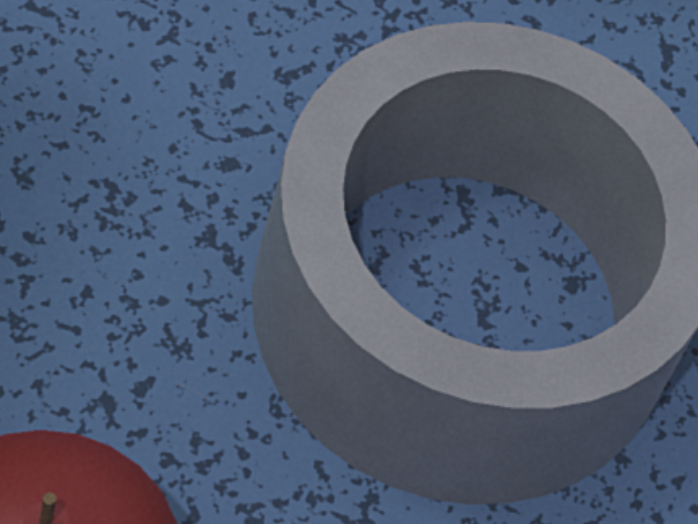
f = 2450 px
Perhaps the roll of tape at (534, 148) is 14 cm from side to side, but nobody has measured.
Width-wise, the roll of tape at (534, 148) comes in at 10 cm.
